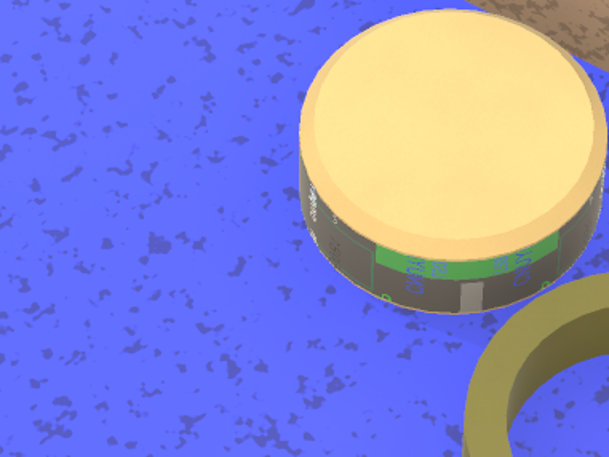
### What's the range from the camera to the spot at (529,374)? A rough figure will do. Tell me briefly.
Looks like 124 cm.

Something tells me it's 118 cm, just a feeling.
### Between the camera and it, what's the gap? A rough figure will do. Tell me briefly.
Somewhere near 124 cm.

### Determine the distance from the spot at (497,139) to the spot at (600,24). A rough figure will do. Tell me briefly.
Close to 6 cm.

